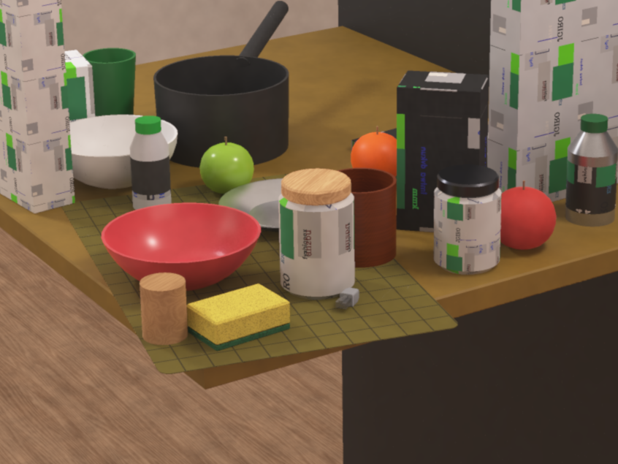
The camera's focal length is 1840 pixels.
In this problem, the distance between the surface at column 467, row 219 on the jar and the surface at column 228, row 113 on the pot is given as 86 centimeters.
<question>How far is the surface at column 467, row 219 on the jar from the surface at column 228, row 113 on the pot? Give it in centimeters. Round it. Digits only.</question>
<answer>86</answer>
